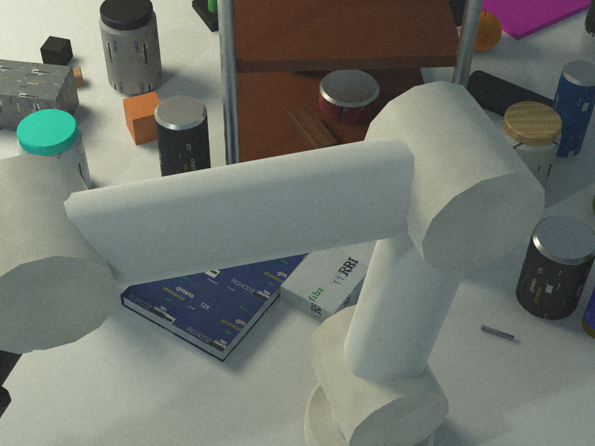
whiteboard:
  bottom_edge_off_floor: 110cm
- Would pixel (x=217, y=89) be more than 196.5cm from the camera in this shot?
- No
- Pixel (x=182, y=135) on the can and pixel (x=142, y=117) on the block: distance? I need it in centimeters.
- Approximately 14cm
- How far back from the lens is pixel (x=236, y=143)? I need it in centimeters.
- Approximately 122.3cm
